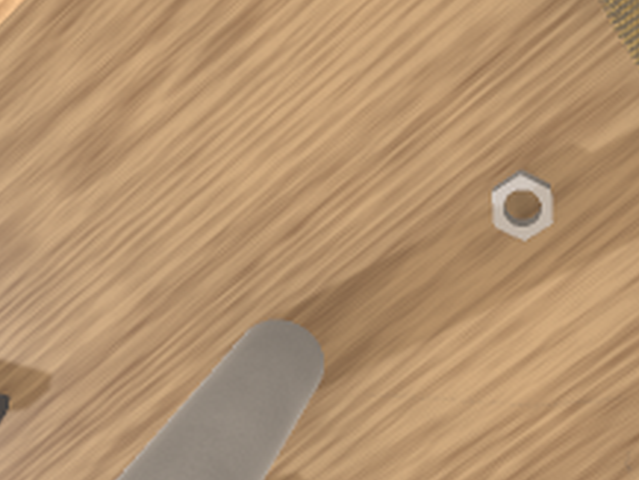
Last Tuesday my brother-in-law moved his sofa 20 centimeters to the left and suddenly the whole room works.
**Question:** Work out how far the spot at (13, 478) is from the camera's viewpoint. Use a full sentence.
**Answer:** The distance from the camera to the spot at (13, 478) is 25 centimeters.

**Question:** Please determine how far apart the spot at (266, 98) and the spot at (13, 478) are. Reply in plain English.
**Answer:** Straight-line distance, the spot at (266, 98) to the spot at (13, 478): 11.7 centimeters.

